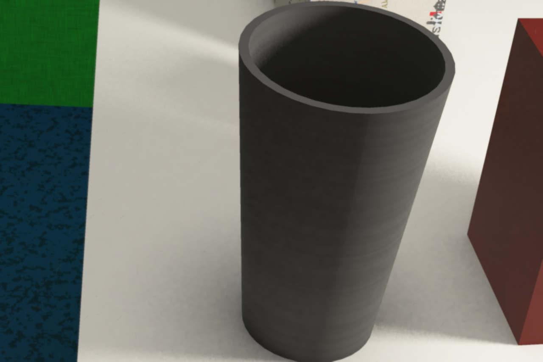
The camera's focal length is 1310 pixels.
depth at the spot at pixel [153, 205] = 19.5 inches
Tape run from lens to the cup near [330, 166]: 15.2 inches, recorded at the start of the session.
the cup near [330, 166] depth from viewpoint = 15.2 inches
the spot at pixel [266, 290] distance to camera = 16.9 inches
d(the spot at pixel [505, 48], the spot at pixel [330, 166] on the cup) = 10.7 inches
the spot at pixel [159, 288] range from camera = 18.4 inches
